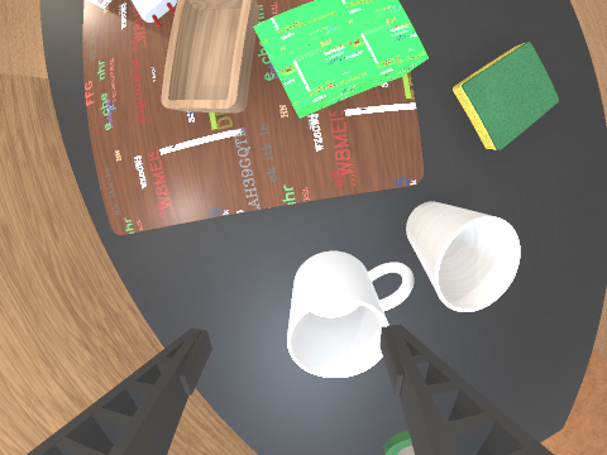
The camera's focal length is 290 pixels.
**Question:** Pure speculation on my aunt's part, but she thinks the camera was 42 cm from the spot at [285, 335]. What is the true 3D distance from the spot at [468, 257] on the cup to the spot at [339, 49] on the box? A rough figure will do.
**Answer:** 21 cm.

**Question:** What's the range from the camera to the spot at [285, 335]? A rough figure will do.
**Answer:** 32 cm.

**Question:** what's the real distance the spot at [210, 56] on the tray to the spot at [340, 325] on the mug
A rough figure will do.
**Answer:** 30 cm.

